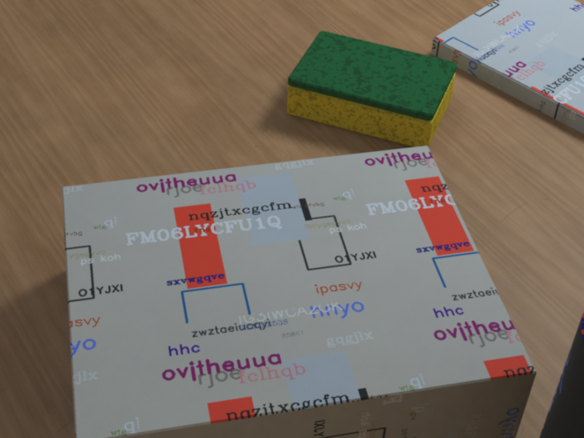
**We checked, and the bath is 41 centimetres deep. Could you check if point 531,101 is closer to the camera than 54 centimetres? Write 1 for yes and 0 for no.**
0

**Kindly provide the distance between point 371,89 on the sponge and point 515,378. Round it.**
~26 centimetres

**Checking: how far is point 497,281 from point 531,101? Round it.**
roughly 18 centimetres

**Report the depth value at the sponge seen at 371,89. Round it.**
The sponge seen at 371,89 sits about 65 centimetres away.

